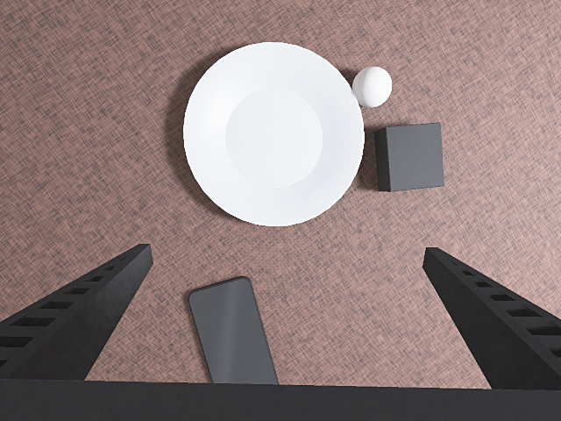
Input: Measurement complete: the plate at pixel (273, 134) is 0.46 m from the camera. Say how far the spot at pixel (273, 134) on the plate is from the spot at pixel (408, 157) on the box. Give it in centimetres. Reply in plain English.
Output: The direct distance between the spot at pixel (273, 134) on the plate and the spot at pixel (408, 157) on the box works out to 18.4 centimetres.
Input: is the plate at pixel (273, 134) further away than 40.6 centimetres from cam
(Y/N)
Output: Y.
